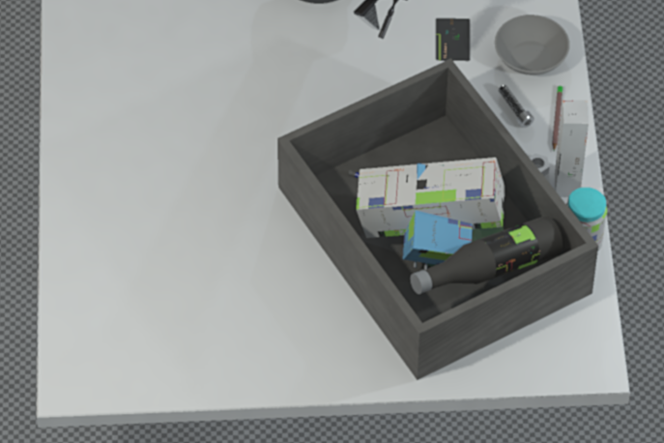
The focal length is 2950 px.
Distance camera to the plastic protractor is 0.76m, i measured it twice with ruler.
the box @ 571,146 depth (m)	4.32
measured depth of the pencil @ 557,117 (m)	4.5
